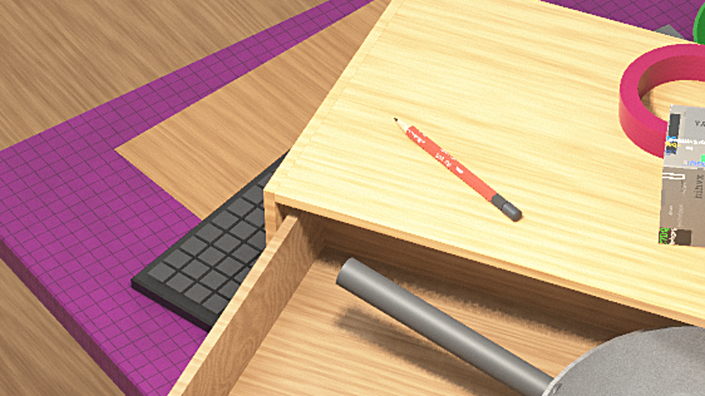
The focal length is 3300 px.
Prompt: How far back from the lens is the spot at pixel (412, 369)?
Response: 2.29 metres

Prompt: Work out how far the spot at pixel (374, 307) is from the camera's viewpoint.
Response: 2.34 metres

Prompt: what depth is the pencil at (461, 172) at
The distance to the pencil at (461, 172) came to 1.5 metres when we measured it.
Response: 1.5 metres

